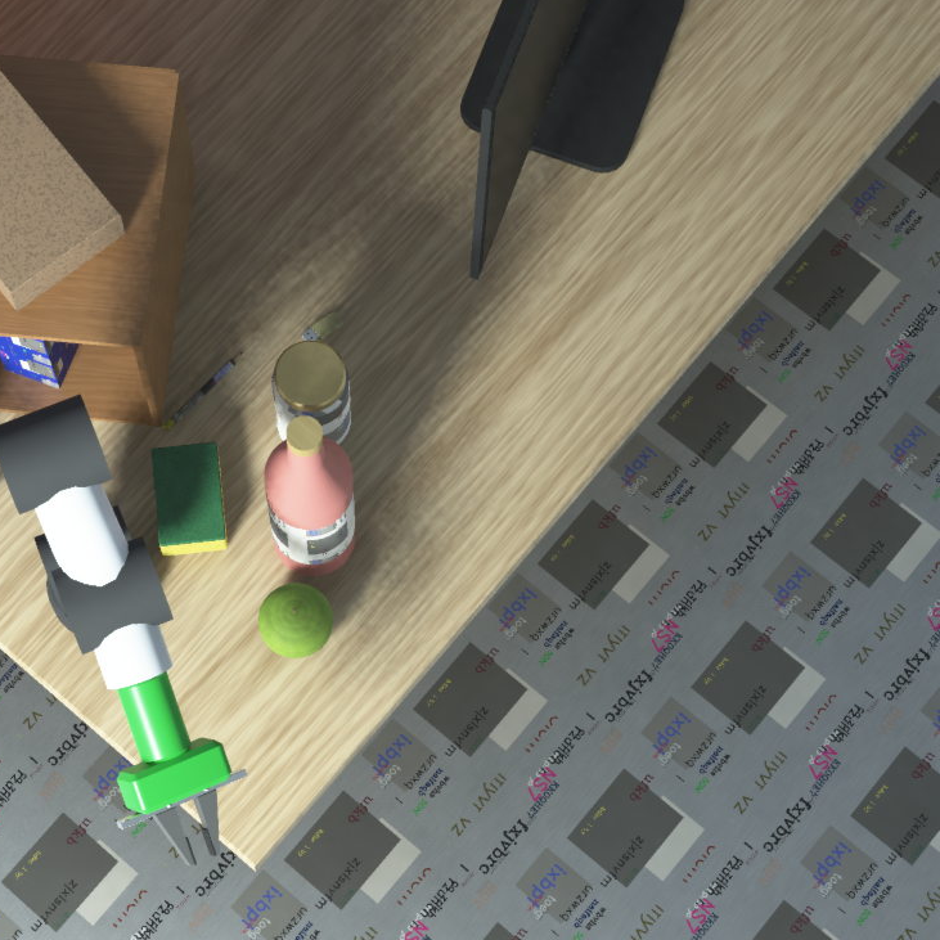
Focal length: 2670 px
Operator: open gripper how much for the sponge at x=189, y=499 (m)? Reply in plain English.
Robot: The span of the sponge at x=189, y=499 from edge to edge is 0.06 m.
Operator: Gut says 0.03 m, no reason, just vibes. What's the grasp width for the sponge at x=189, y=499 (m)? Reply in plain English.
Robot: The sponge at x=189, y=499 measures 0.06 m across.
